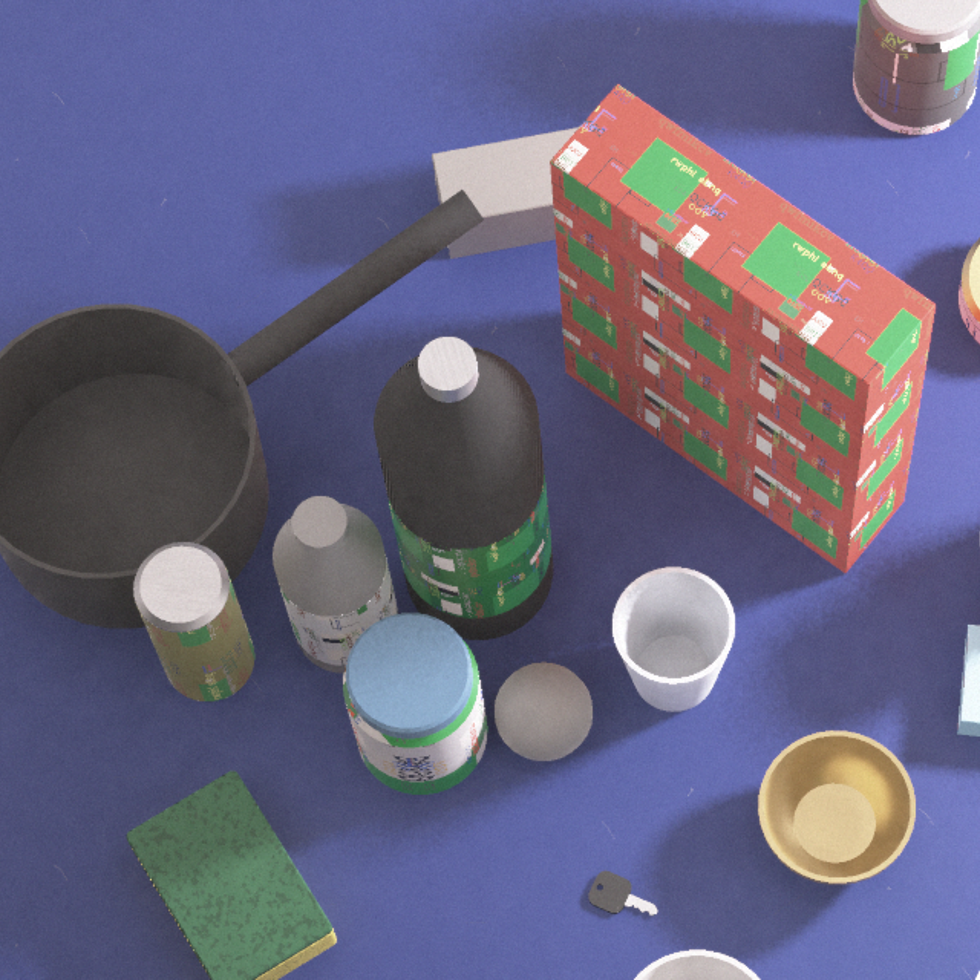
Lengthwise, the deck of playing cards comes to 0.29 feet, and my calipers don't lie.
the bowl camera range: 6.8 feet
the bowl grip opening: 0.3 feet
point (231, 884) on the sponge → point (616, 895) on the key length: 0.7 feet
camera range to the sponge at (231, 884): 6.6 feet
